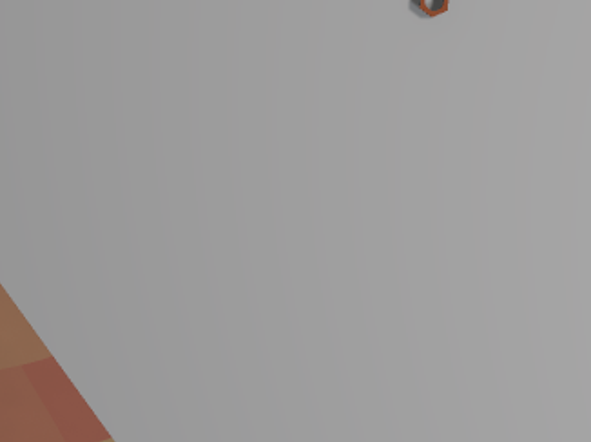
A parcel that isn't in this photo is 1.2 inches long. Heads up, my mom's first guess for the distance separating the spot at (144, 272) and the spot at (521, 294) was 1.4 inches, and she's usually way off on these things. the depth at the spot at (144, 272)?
About 12.6 inches
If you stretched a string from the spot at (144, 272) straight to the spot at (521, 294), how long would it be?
About 6 inches
